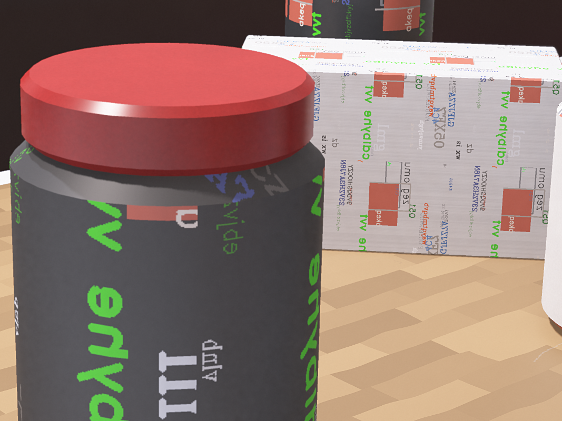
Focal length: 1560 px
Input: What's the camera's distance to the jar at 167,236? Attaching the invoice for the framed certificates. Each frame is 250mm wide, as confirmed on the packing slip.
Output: Approximately 324mm.
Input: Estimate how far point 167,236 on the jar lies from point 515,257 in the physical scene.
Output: Approximately 345mm.
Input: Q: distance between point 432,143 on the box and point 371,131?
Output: Approximately 25mm.
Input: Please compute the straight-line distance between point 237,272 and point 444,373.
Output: Approximately 219mm.
